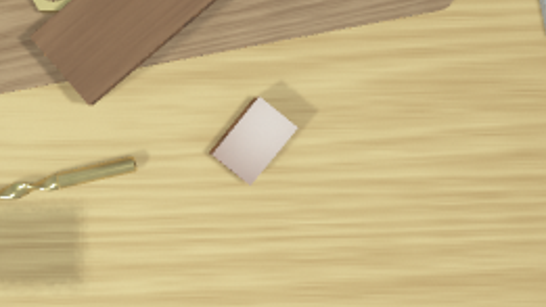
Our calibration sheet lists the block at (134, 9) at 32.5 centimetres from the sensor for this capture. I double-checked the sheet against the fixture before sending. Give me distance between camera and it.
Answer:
32.5 centimetres
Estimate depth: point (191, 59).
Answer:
About 37.4 centimetres
